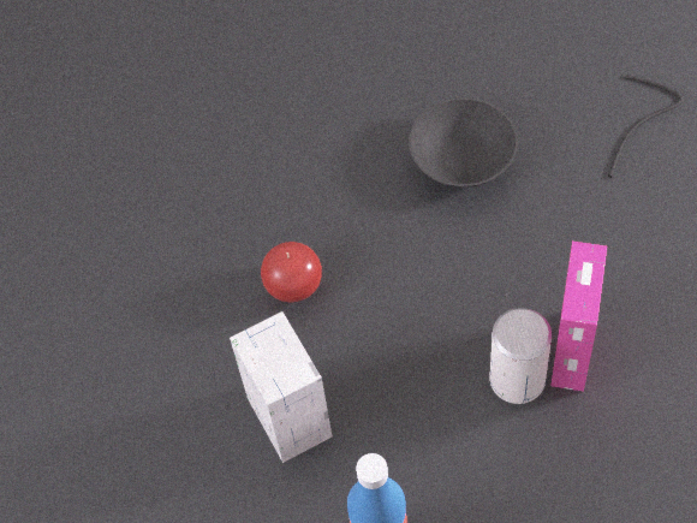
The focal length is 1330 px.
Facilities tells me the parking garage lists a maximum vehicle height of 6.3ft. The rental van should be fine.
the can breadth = 0.2ft
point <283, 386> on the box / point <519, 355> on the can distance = 0.9ft
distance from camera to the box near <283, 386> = 4.7ft
